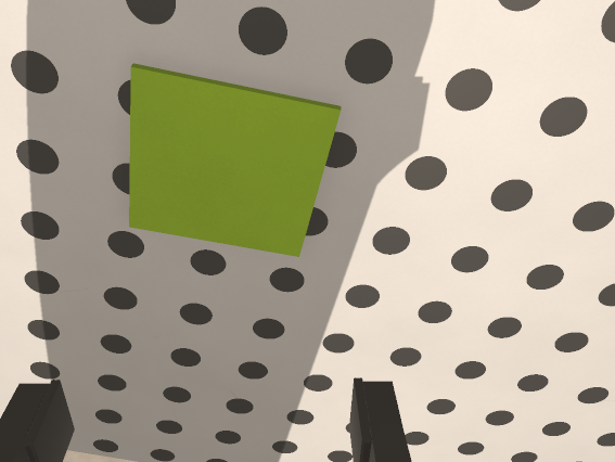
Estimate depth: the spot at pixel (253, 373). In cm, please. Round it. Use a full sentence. The distance from the camera to the spot at pixel (253, 373) is 25cm.
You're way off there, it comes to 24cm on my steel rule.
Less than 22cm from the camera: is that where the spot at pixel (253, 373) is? No.
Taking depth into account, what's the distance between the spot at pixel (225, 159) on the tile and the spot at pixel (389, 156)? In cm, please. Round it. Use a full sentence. Going straight from the spot at pixel (225, 159) on the tile to the spot at pixel (389, 156) covers 5cm.
